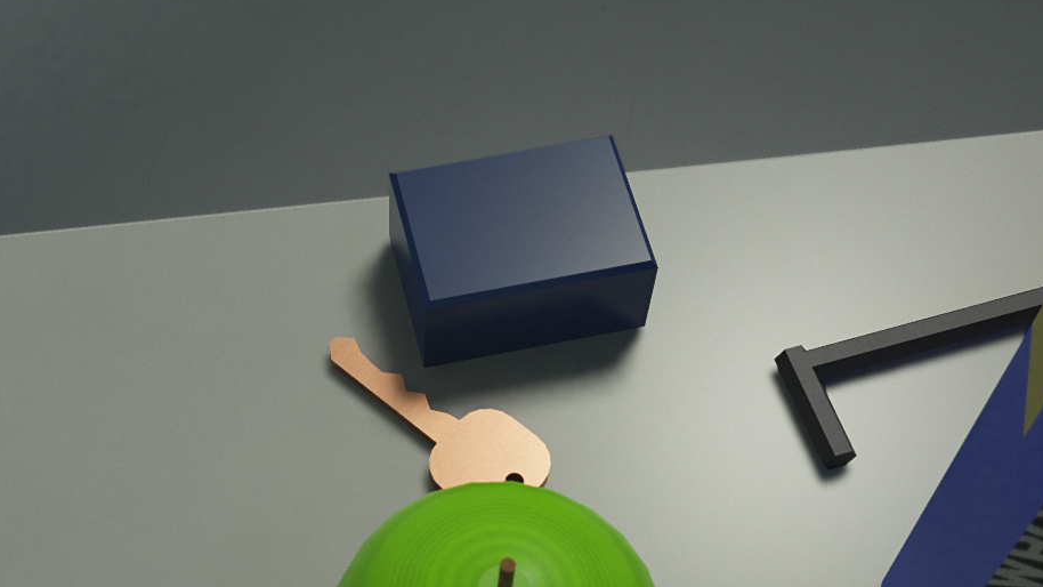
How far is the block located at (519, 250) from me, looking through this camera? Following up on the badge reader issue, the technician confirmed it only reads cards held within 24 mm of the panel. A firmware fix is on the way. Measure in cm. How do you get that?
Real size ≈ 5.1 cm
Endpoints: (399, 271), (643, 226)
Size in pixels = sqrt((643 - 399)^2 + (271 - 226)^2) = 248 px
Focal length ≈ 1790 px
Distance = focal length * real size / size in pixels = 1790 * 5.1 / 248 = 36.8 cm
